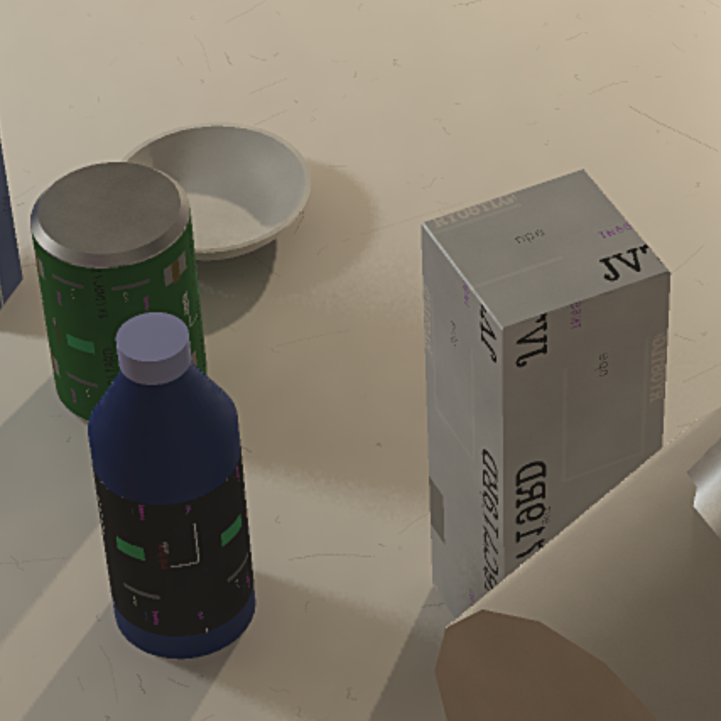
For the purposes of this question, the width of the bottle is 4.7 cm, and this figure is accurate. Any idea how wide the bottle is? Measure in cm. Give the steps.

True span = 4.7 cm (given)
Answer: 4.7 cm
